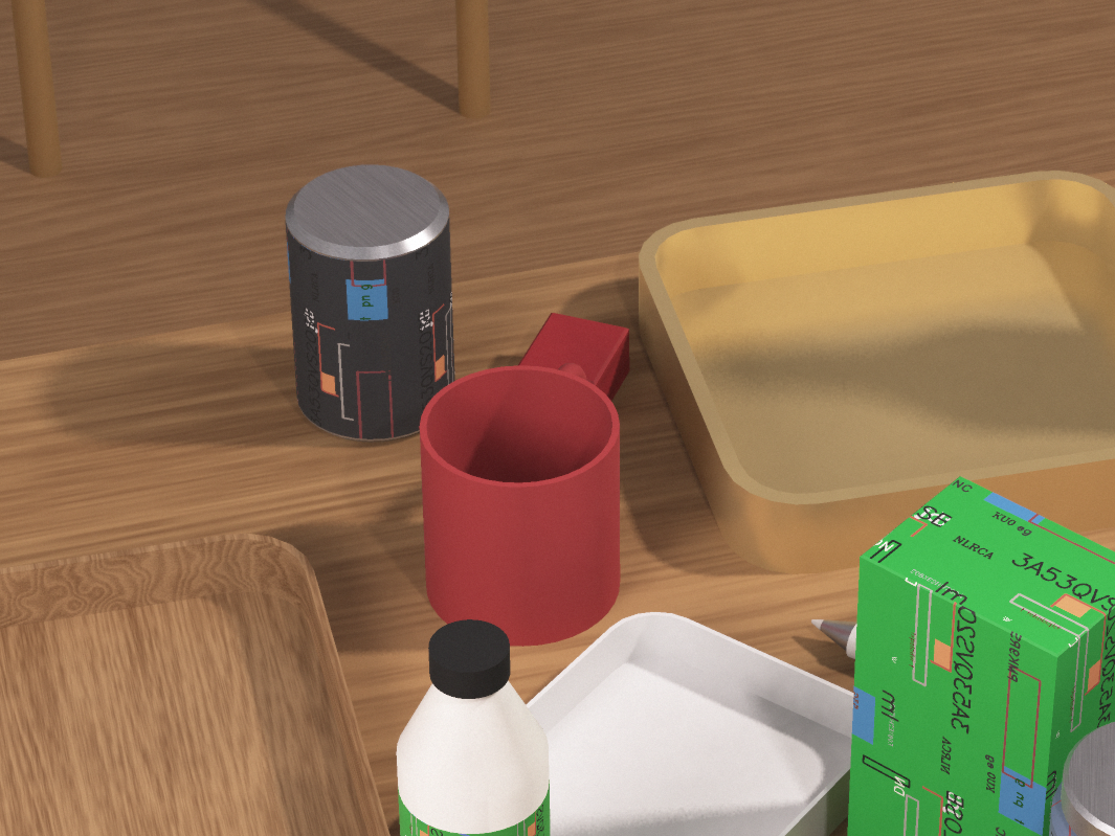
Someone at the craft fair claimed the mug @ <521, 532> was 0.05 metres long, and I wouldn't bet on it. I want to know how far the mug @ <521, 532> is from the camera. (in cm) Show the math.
Actual size ~ 12.2 cm
Opposite edges: (516, 366), (528, 644)
Size in pixels = sqrt((528 - 516)**2 + (644 - 366)**2) = 278 px
Focal length ~ 4010 px
Depth = focal length * actual size / size in pixels = 4010 * 12.2 / 278 = 176.0 cm
